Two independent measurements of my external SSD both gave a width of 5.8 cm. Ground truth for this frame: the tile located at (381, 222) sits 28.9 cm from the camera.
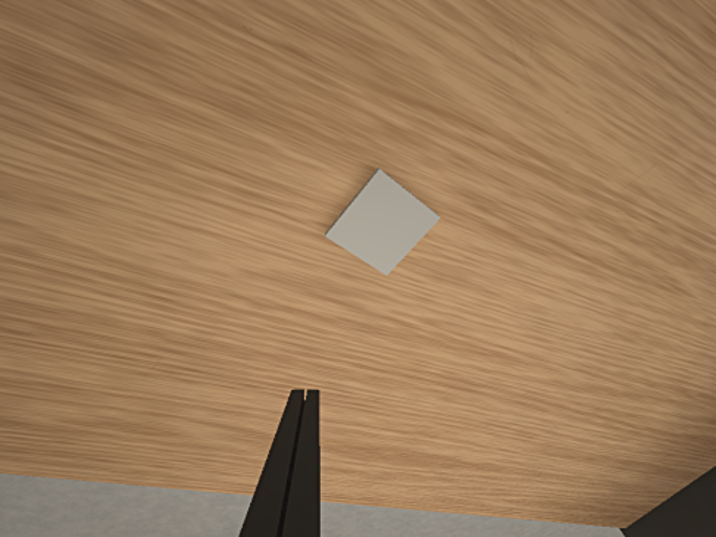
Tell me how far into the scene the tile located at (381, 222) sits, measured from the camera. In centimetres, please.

28.9 cm

